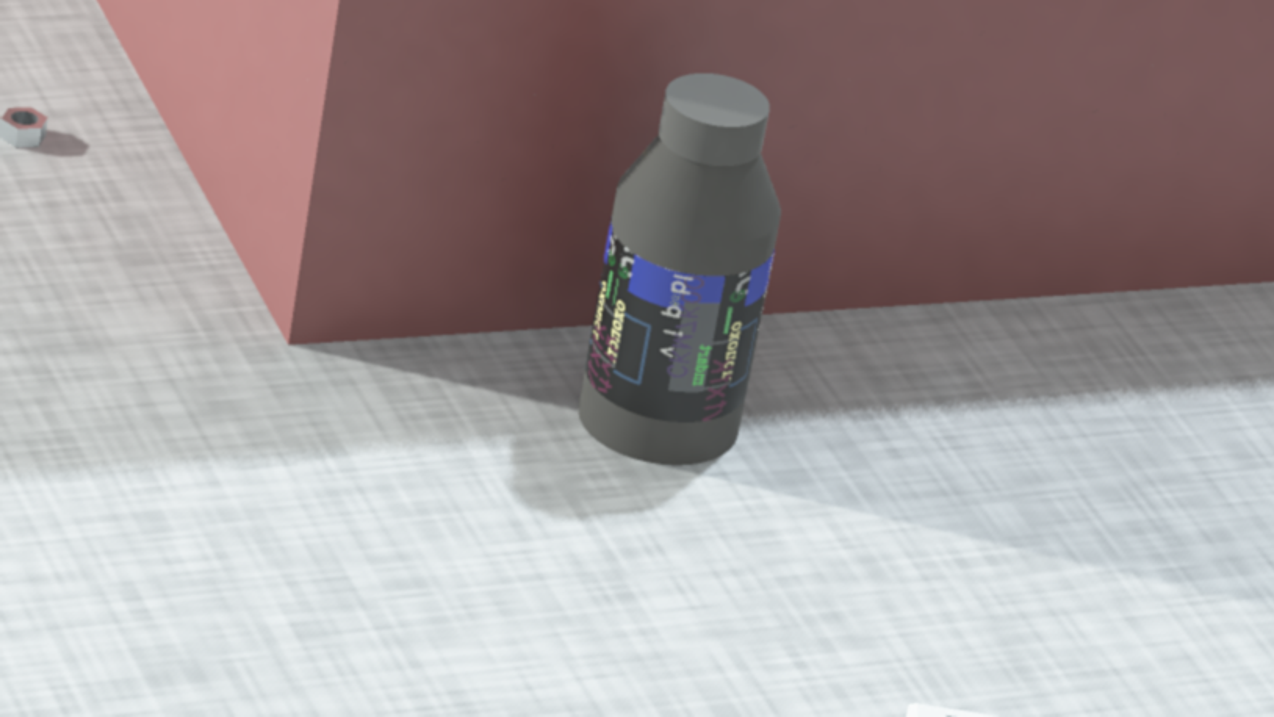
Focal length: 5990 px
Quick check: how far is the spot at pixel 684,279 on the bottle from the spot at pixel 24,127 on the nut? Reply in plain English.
It comes to 0.24 m.
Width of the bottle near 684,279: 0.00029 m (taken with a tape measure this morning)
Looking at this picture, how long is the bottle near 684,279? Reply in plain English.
Around 0.12 m long.
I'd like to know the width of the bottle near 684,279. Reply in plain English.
0.00029 m can't be right. It looks like about 0.05 m.
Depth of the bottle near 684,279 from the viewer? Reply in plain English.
About 1.71 m from the camera.
